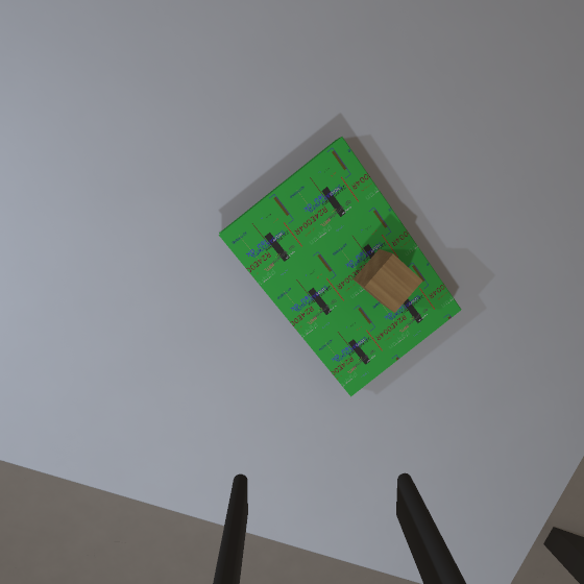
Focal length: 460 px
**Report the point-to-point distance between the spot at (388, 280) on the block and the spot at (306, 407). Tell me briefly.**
The distance is about 16.4 cm.

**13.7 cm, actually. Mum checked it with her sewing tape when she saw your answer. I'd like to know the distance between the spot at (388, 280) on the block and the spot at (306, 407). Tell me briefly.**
I'll go with the given 13.7 cm.

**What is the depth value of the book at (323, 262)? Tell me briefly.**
The camera is 34.7 cm from the book at (323, 262).

